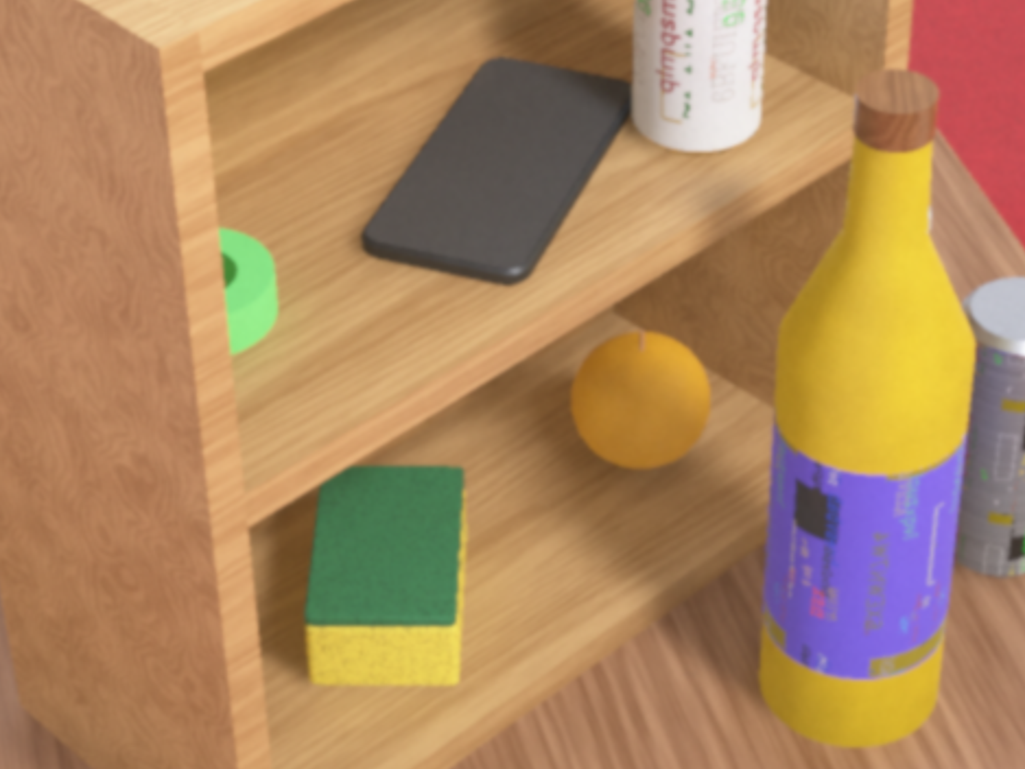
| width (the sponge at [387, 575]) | 65 mm |
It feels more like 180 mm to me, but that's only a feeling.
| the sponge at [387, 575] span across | 65 mm |
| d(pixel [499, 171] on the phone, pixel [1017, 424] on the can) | 251 mm |
